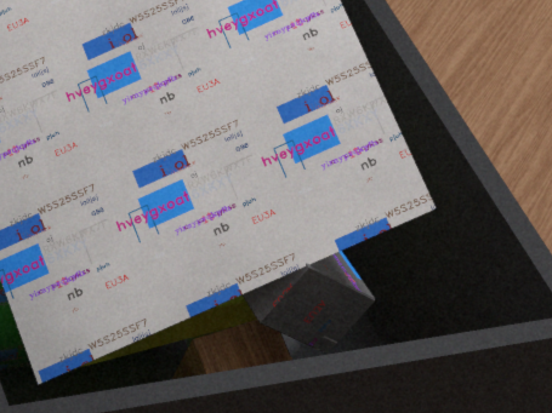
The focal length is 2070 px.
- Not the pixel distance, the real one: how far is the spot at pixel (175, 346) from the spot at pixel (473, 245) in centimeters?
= 19.6
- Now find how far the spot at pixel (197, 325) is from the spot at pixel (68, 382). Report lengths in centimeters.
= 10.4
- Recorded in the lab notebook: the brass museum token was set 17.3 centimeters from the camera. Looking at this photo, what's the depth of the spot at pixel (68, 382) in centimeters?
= 113.6
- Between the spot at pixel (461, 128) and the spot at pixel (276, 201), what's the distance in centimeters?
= 13
